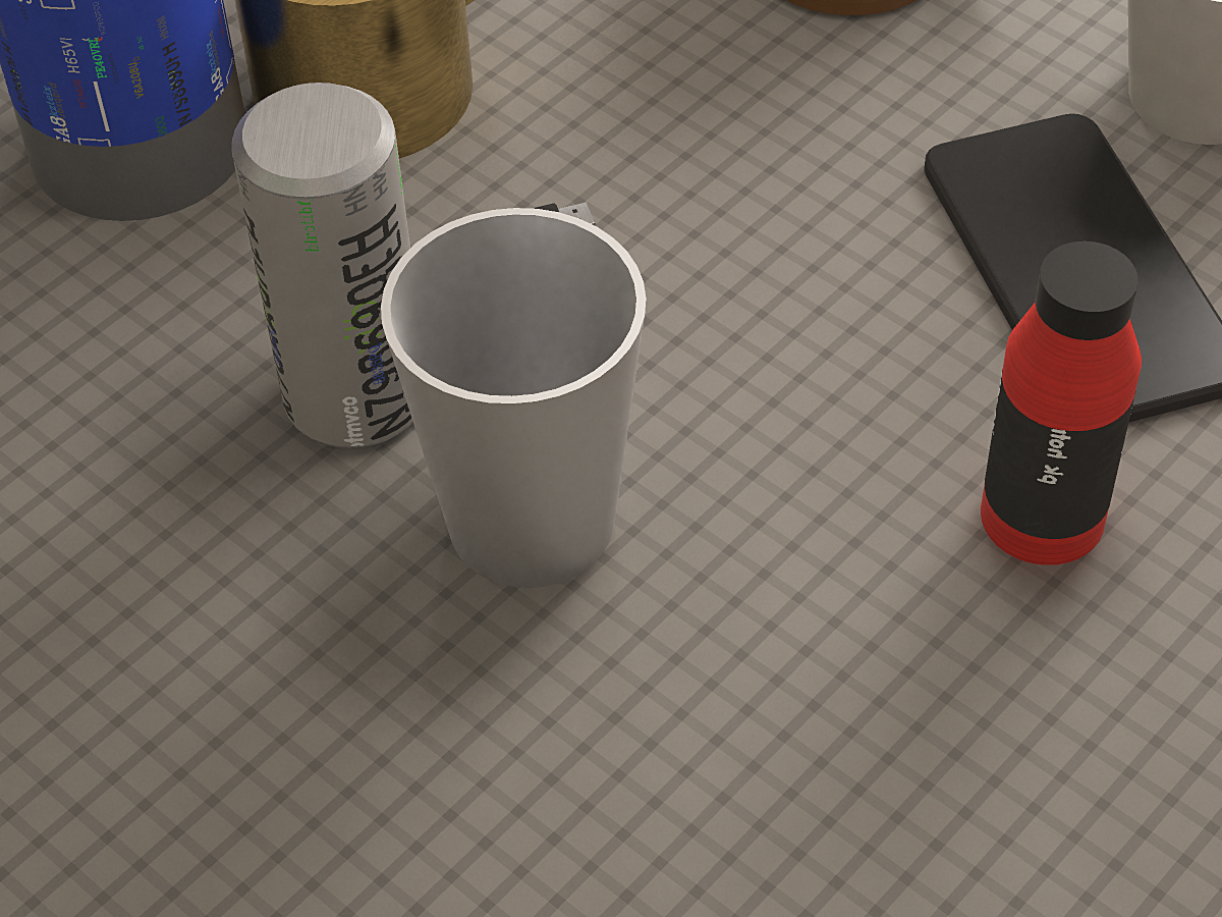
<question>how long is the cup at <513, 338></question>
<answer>0.129 m.</answer>
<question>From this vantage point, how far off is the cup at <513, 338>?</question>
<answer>0.803 m.</answer>
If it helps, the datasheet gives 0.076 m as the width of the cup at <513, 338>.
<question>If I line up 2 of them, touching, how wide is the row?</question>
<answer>0.152 m.</answer>
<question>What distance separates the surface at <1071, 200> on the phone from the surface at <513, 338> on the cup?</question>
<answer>0.244 m.</answer>
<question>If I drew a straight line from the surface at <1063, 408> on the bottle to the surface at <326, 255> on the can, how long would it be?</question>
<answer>0.243 m.</answer>
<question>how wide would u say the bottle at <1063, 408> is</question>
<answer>0.042 m.</answer>
